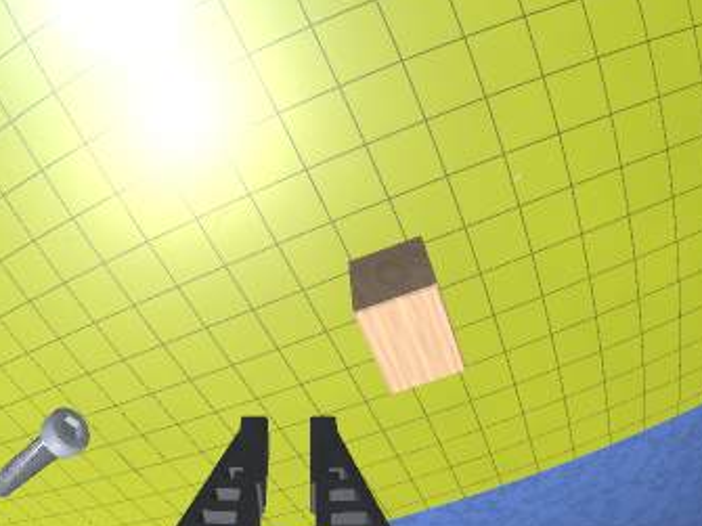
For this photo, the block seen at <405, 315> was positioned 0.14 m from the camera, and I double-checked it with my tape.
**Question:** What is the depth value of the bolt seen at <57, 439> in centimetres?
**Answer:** 17.3

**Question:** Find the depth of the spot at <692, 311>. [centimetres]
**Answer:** 18.1

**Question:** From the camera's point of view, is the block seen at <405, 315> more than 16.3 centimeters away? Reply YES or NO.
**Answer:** NO

